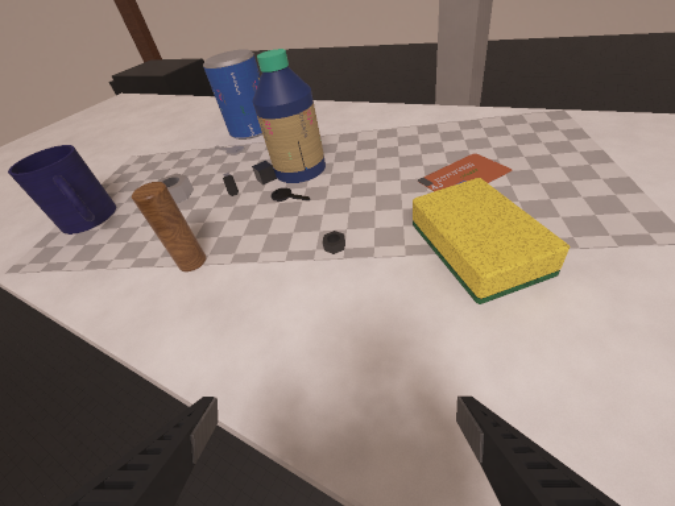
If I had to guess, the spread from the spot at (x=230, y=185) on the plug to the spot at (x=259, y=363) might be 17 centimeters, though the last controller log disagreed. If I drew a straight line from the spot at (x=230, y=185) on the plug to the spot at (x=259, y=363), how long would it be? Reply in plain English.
About 24.6 centimeters apart.

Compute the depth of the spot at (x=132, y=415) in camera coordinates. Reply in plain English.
124.2 centimeters, roughly.

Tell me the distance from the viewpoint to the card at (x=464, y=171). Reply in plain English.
The camera is 37.5 centimeters from the card at (x=464, y=171).

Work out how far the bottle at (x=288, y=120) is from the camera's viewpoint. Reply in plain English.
It's about 36.3 centimeters away.

